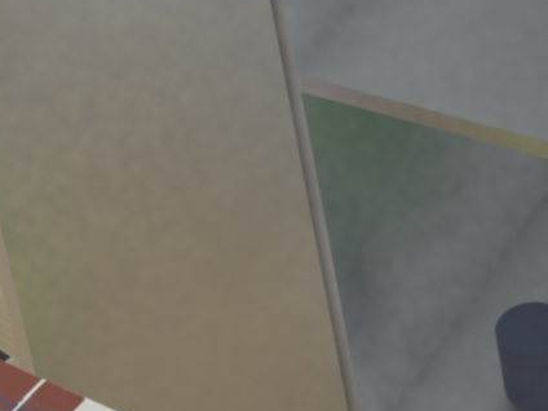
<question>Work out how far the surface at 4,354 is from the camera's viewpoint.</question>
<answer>7.7 ft</answer>
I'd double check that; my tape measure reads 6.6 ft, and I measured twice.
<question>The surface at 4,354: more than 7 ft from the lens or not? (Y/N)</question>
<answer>N</answer>
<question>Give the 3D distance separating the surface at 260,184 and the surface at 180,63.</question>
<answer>0.2 ft</answer>
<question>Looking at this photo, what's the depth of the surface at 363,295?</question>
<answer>6.3 ft</answer>
